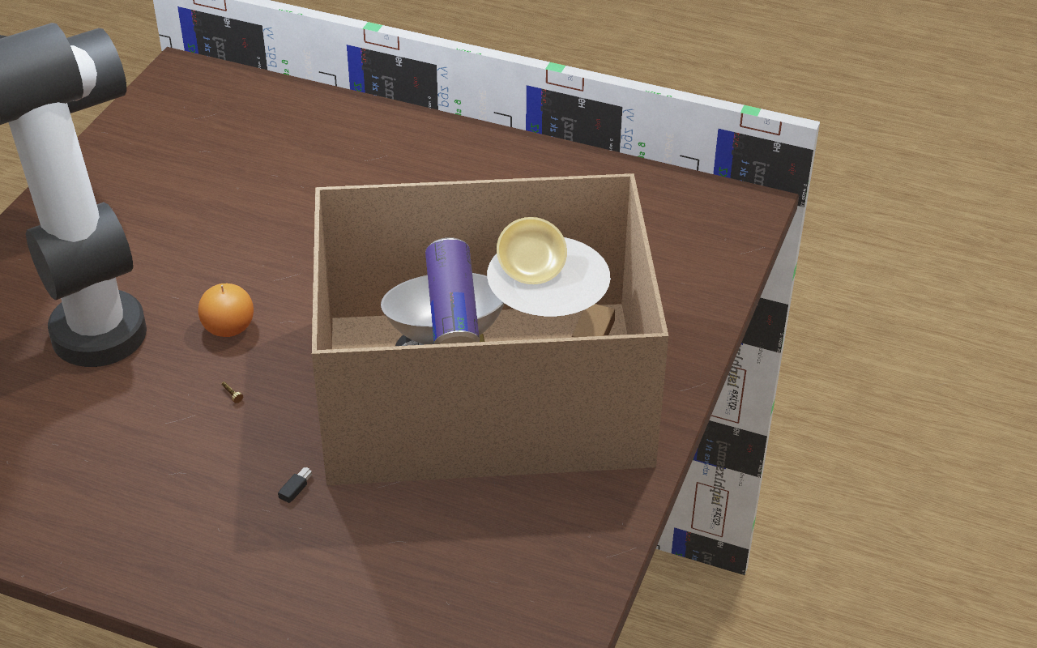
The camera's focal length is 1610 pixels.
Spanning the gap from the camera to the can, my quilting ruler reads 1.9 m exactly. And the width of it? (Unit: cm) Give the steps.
Distance from the camera = 190.0 cm (from the question)
Edges: (430, 292), (473, 288)
Apparent span = sqrt((473 - 430)^2 + (292 - 288)^2) = 43 px
Physical span = distance from the camera * apparent span / focal length = 190.0 * 43 / 1610 = 5.1 cm
